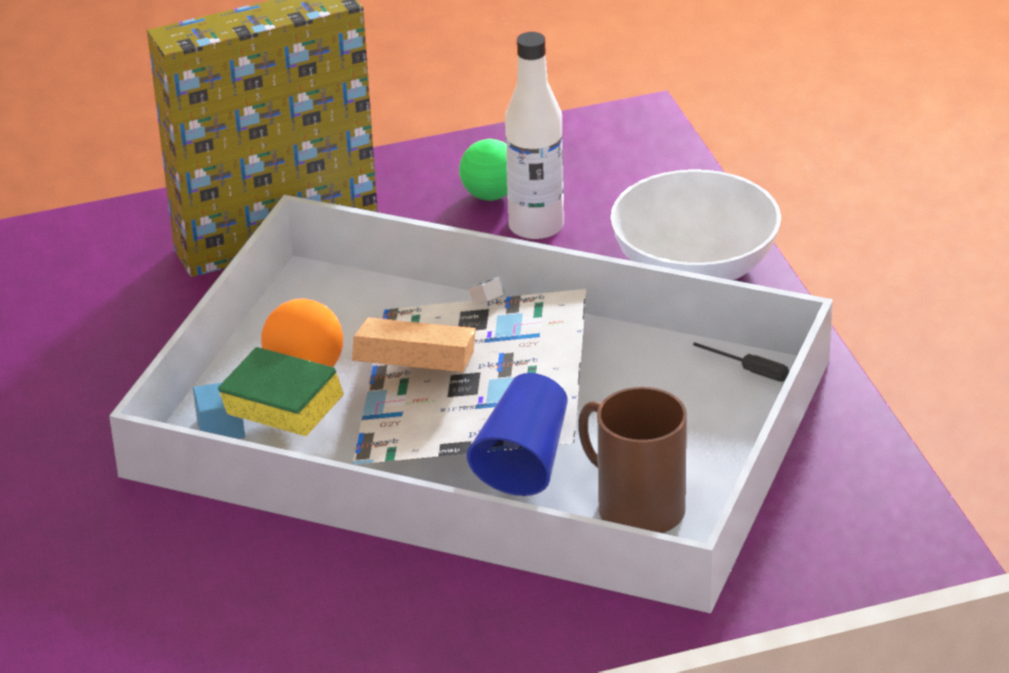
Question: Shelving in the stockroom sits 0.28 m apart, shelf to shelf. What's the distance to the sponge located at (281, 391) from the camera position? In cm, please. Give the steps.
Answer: True size ≈ 10.8 cm
Endpoints: (229, 376), (333, 405)
Size in the image = √((333 - 229)² + (405 - 376)²) = 108 px
Focal length ≈ 2750 px
Depth = focal length × true size / size in the image = 2750 × 10.8 / 108 = 275.0 cm
